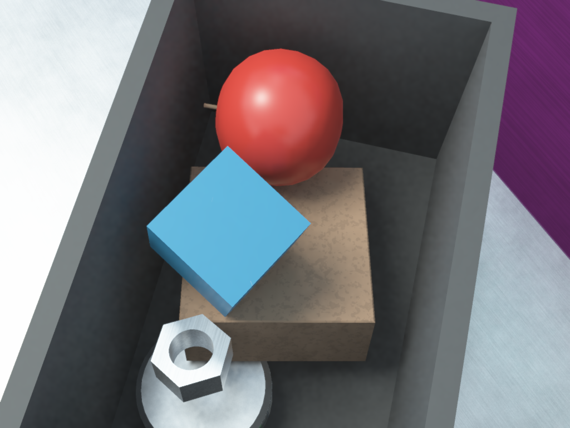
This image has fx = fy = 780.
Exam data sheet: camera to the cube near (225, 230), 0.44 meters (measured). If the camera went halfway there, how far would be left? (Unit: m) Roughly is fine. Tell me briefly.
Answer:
That would be 0.22 meters.
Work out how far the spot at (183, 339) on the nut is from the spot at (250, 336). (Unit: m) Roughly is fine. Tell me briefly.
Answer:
I get 0.05 meters.
